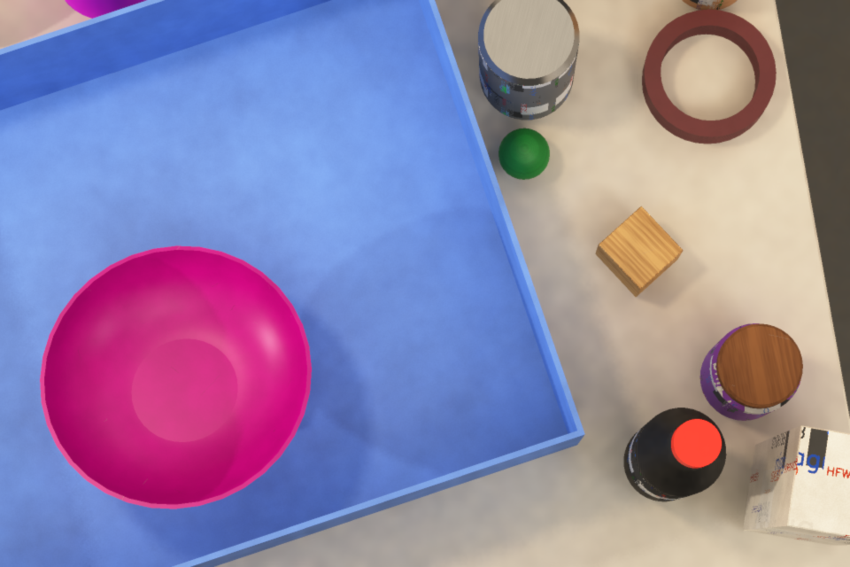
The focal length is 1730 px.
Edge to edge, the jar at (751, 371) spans 6.3 cm.
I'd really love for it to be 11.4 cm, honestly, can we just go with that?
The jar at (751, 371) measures 6.3 cm across.
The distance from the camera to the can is 125.8 cm.
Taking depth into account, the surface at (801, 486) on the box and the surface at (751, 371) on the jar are 13.7 cm apart.
